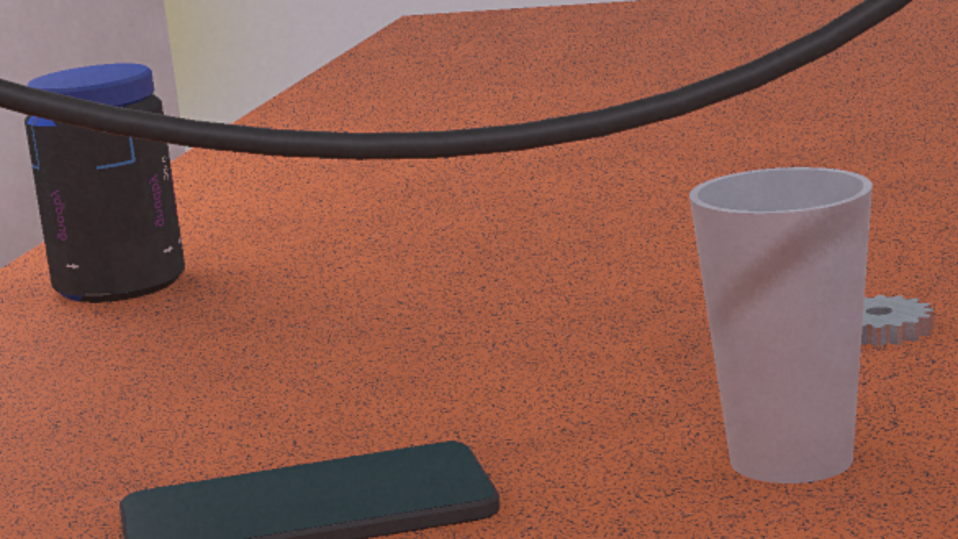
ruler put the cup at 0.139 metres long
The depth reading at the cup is 0.811 metres.
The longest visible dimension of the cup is 0.139 metres.
